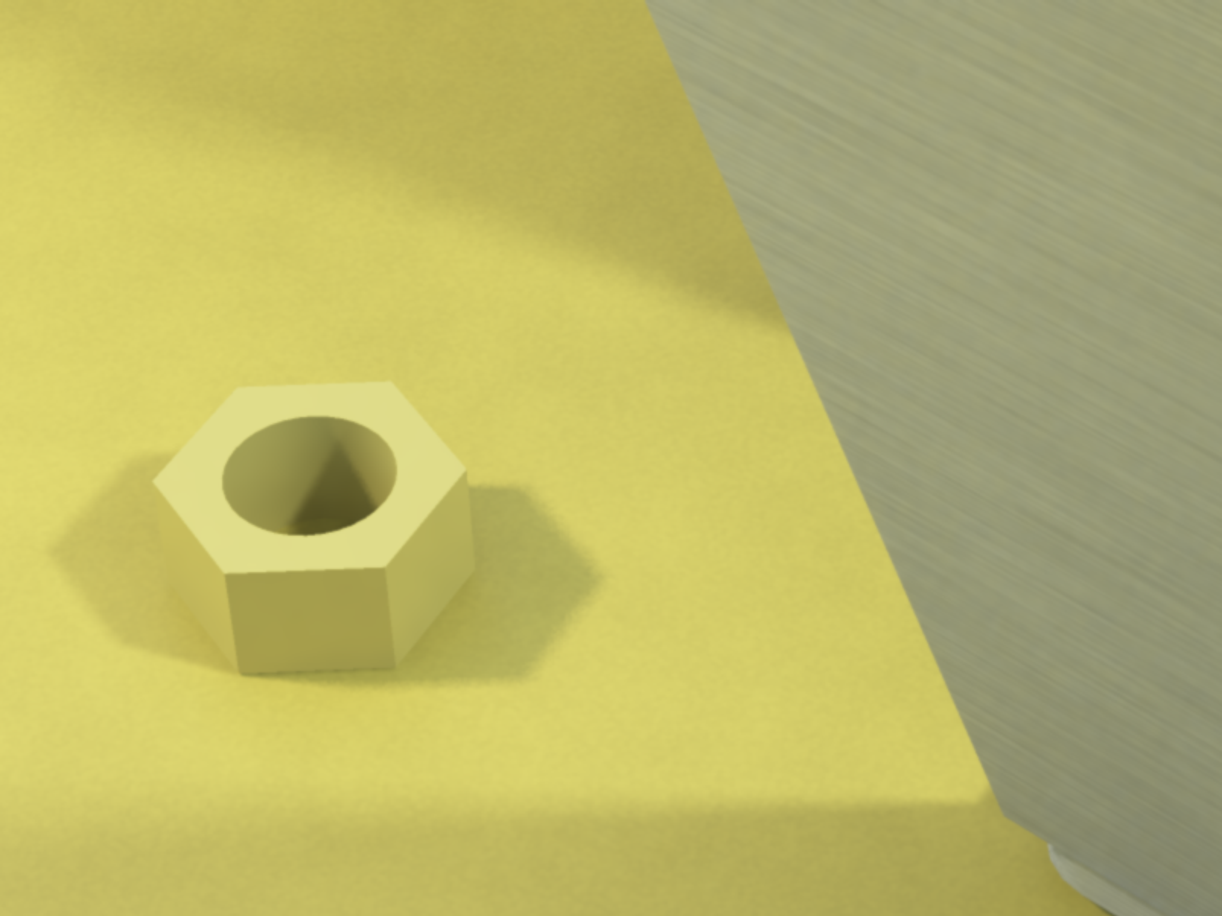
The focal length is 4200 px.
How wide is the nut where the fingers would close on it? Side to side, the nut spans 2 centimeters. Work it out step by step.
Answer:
Real span ≈ 2.0 cm (your figure)
No estimate is needed, so the answer is 2.0 cm.
